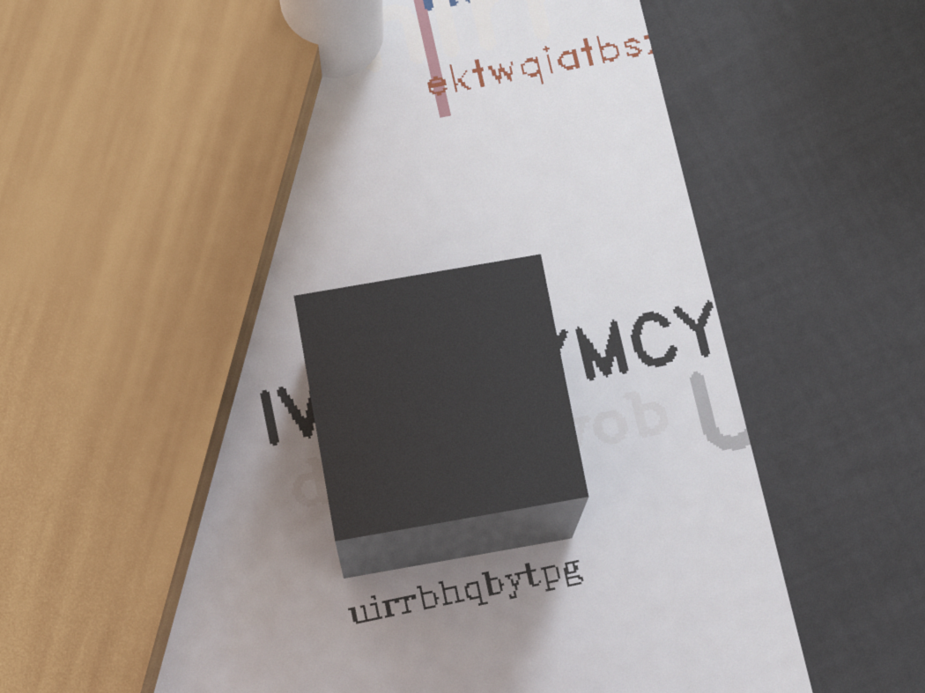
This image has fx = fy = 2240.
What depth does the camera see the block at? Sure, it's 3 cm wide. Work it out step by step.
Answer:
Physical span = 3.0 cm (given)
Edges: (317, 437), (568, 394)
Span in the image = sqrt((568 - 317)^2 + (437 - 394)^2) = 255 px
Distance from the camera = focal length * physical span / span in the image = 2240 * 3.0 / 255 = 26.4 cm
